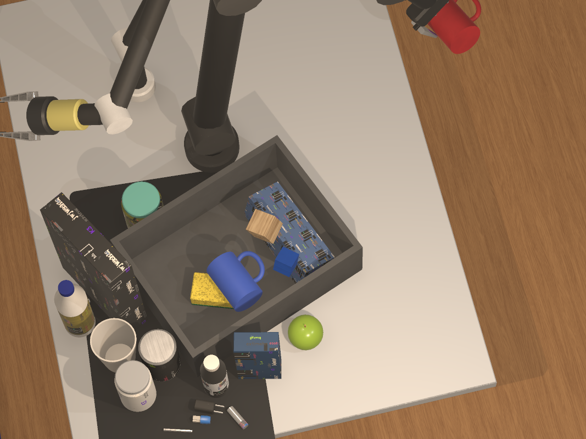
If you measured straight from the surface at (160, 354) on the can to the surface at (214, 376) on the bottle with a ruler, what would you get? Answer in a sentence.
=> My estimate is 0.4 feet.
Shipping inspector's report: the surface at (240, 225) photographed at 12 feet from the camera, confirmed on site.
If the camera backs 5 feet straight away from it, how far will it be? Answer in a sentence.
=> That would be 17 feet.
